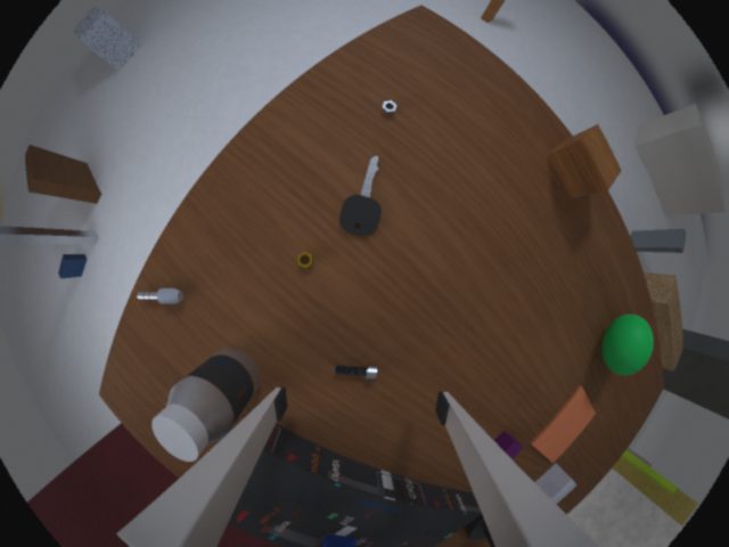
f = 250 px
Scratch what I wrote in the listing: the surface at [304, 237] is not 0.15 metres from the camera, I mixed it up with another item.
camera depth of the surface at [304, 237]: 0.168 metres.
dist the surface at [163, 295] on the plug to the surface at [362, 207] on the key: 0.166 metres.
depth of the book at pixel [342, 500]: 0.148 metres.
